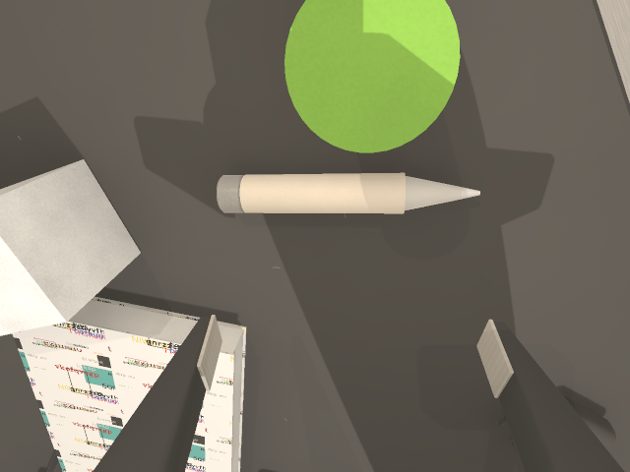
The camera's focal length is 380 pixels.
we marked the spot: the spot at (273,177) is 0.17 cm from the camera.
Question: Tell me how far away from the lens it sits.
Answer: Roughly 0.166 metres. The 0.17 cm figure must have the wrong number or unit.

